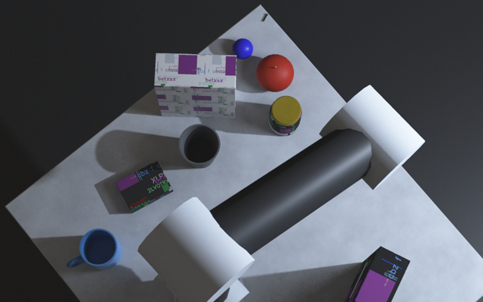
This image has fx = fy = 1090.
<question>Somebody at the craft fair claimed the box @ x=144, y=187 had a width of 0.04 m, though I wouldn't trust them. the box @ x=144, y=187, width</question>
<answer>~0.09 m</answer>
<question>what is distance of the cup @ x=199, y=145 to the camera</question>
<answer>~2.19 m</answer>
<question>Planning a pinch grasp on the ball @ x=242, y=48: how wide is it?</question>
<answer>~0.04 m</answer>
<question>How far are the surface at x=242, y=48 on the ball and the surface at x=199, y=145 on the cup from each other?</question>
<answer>~0.21 m</answer>
